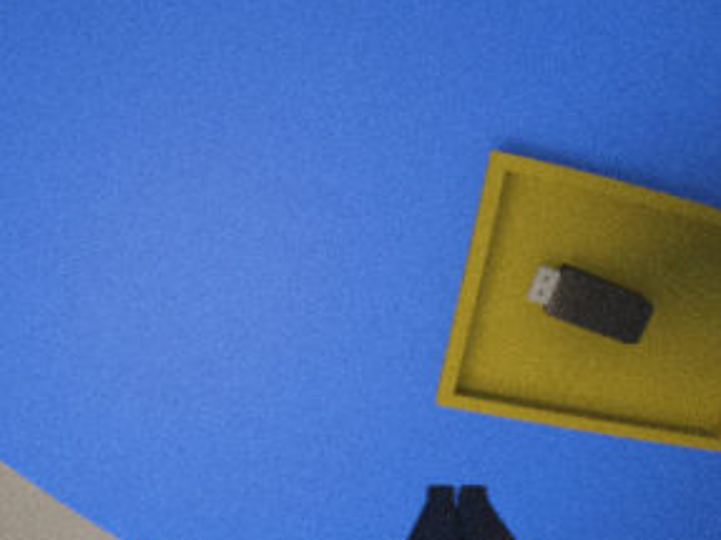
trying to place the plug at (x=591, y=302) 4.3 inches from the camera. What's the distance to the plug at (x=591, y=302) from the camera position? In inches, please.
8.7
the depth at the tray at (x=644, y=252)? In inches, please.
8.8
